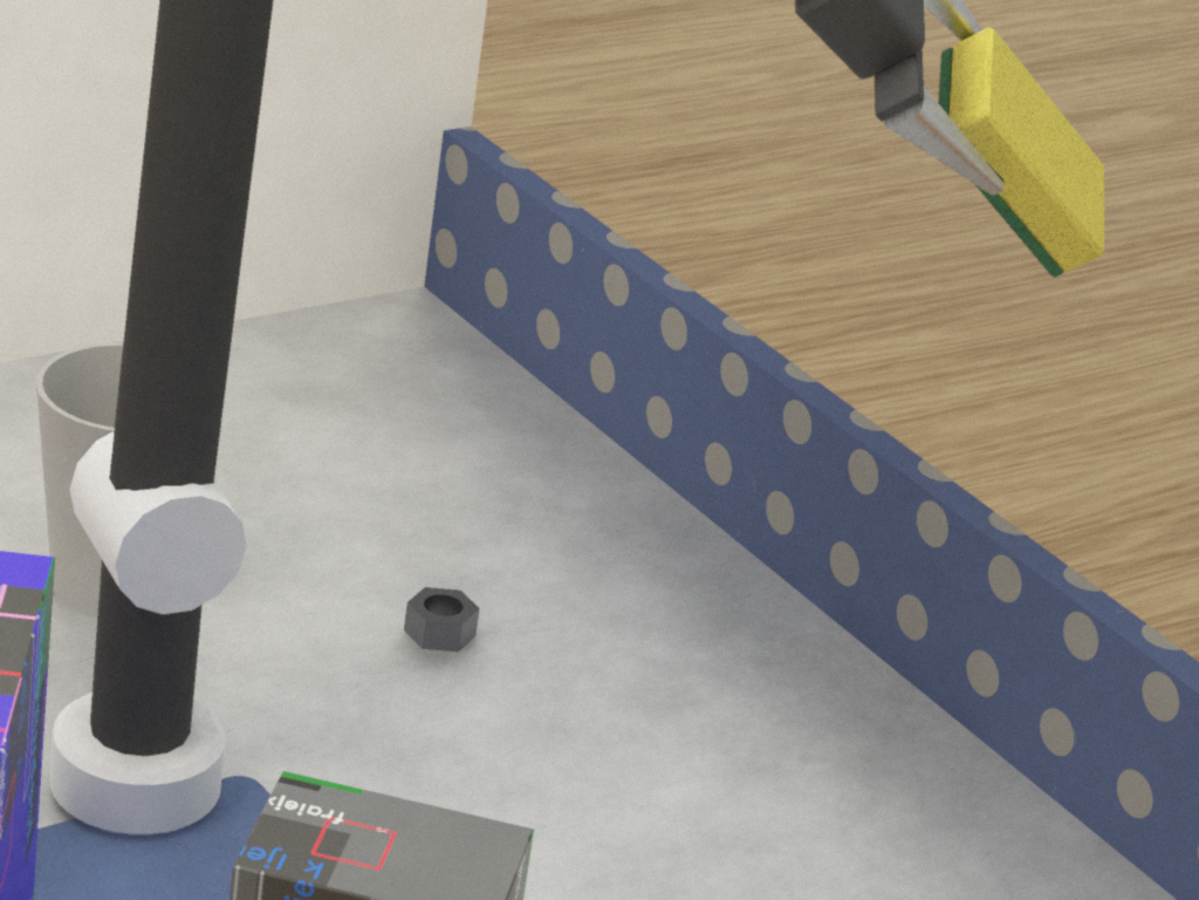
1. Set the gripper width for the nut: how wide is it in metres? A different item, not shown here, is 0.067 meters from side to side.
0.04
